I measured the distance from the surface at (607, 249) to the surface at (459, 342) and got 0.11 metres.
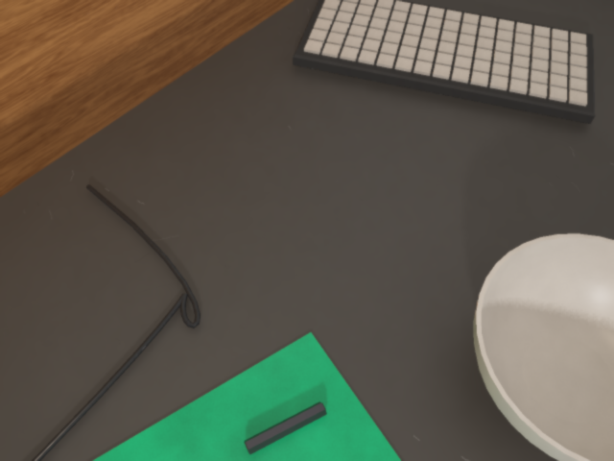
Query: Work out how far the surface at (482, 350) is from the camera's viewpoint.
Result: 0.317 metres
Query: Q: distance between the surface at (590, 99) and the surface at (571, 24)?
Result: 0.126 metres
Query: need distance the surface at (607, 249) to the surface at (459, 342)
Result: 0.11 metres
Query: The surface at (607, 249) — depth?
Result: 0.364 metres
